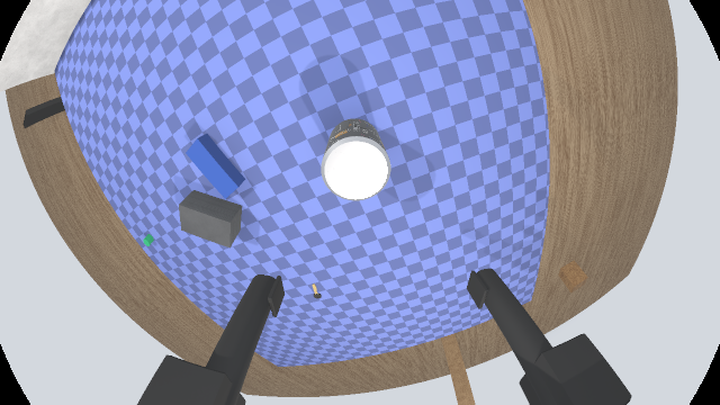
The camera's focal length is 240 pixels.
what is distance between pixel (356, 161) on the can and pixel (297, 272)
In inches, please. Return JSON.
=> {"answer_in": 12.7}
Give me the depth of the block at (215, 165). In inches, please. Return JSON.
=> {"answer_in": 12.5}
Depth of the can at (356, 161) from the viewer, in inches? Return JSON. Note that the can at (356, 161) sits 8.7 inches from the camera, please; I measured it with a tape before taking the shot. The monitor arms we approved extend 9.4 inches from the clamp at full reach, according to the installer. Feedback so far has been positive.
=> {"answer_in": 8.7}
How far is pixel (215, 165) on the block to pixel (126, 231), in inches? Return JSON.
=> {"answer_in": 84.5}
